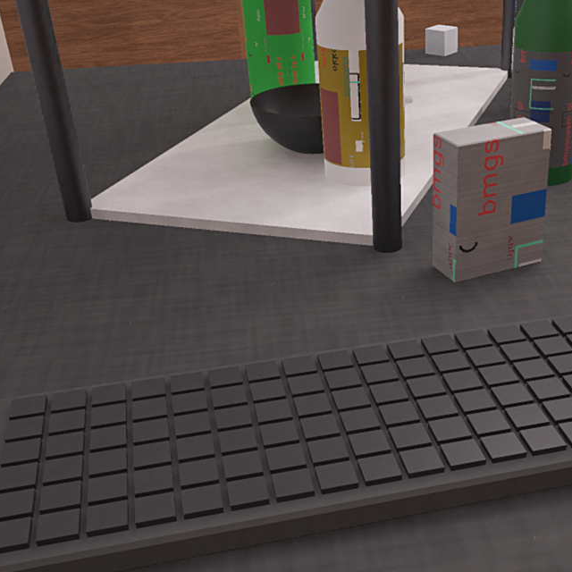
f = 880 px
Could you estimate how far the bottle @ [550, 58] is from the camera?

About 26in.

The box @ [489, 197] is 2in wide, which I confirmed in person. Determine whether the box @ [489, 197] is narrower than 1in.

No.

